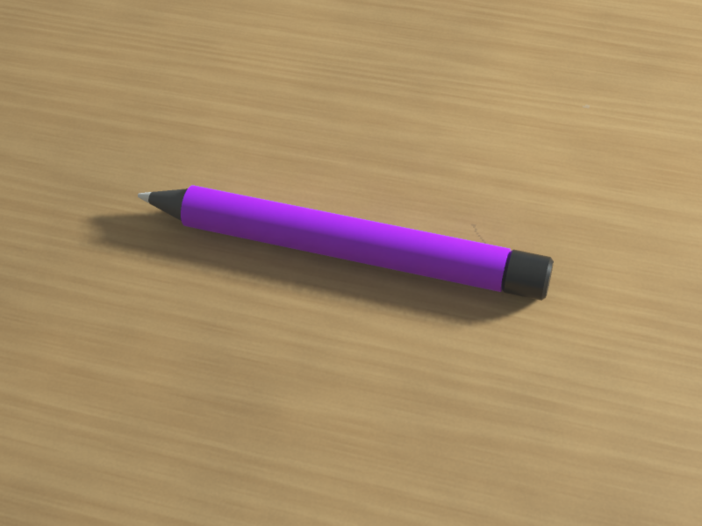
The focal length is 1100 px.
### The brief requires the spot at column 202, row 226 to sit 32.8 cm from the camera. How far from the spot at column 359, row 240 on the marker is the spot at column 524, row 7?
12.2 cm

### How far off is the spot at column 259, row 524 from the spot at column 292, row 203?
10.3 cm

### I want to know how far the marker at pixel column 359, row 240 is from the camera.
31.1 cm

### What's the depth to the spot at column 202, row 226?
32.4 cm

